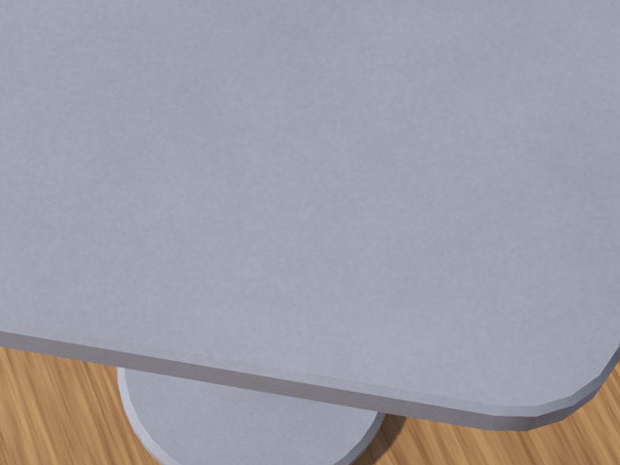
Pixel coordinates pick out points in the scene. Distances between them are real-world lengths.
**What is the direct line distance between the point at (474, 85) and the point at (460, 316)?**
Close to 1.3 in.

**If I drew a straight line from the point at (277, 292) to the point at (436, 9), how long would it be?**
~1.9 in

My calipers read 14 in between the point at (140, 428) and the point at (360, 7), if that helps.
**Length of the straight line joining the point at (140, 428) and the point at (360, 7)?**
The stated value is 14 in.

